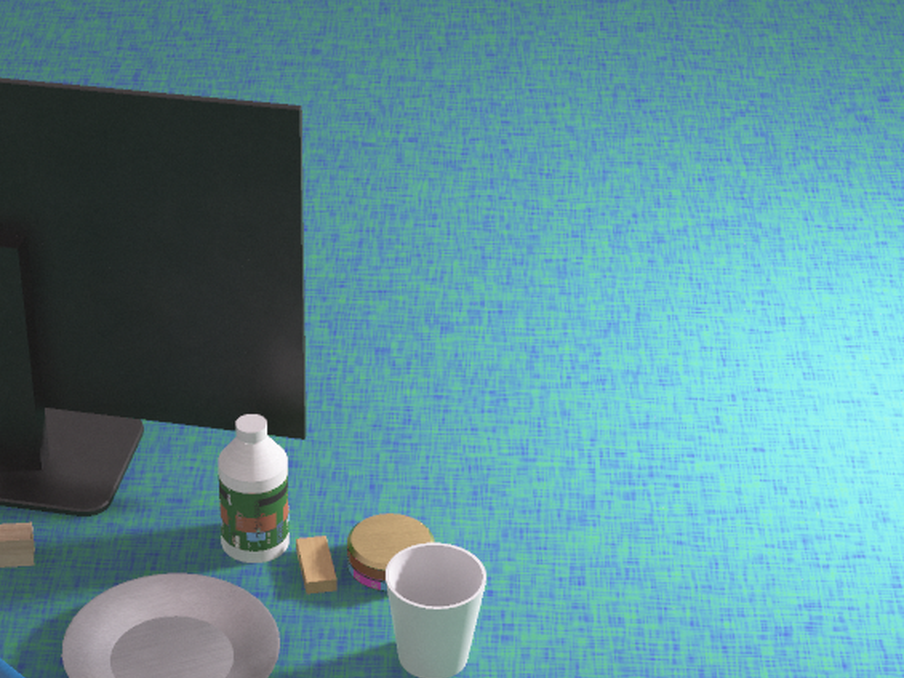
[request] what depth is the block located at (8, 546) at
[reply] It's 7 feet away.
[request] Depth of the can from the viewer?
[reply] I'd estimate 7 feet.
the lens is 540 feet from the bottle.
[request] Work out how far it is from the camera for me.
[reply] It looks closer to 7 feet, so I'd double-check that 540 feet.
